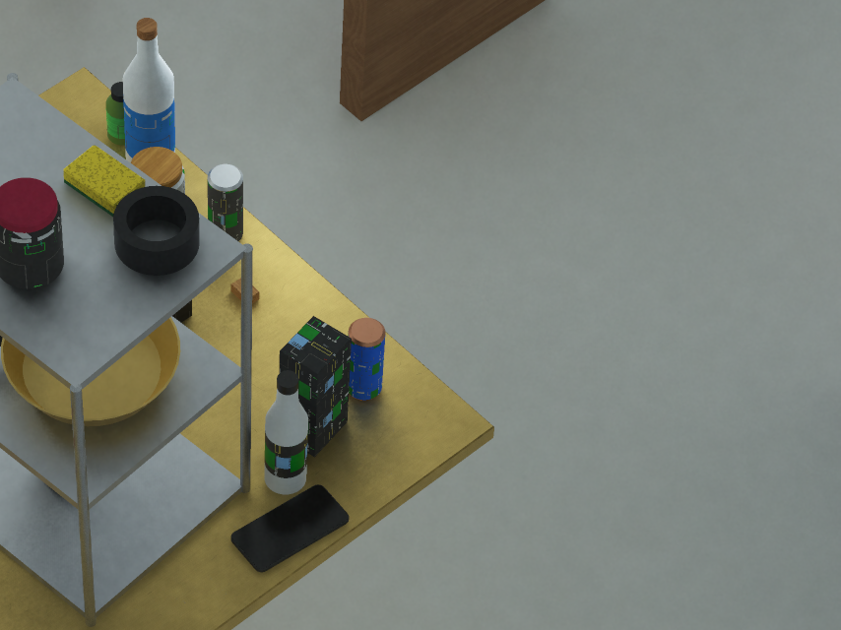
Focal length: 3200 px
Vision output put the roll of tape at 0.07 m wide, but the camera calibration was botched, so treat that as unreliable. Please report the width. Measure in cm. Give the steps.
Depth: about 405.8 cm
Edges: (114, 230), (199, 230)
Apparent size = 199 - 114 = 85 px
True size = depth * apparent size / focal length = 405.8 * 85 / 3200 = 10.8 cm
